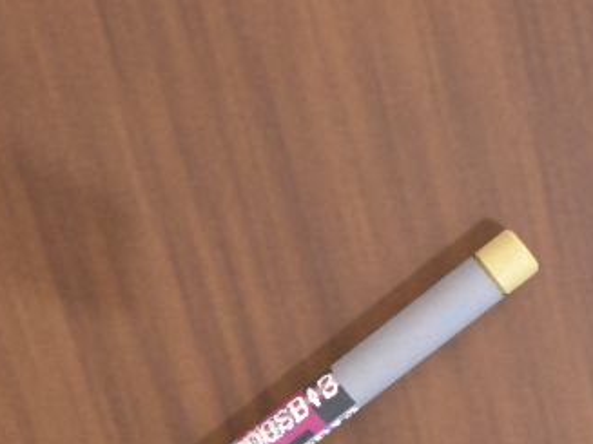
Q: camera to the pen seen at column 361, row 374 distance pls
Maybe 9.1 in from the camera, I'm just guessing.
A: ~8.8 in
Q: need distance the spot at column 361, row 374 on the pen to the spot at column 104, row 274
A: ~2.2 in
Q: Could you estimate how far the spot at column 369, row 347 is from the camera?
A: ~8.8 in
